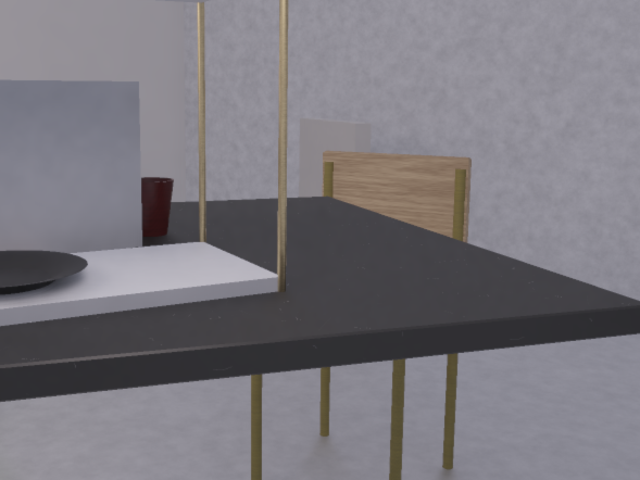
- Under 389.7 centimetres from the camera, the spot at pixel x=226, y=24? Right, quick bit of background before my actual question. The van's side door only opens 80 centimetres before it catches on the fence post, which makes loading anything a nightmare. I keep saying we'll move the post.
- No
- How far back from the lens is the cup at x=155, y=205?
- 110 centimetres
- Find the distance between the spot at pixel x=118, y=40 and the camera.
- 443 centimetres
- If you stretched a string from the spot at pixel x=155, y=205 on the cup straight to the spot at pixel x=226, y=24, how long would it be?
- 392.7 centimetres
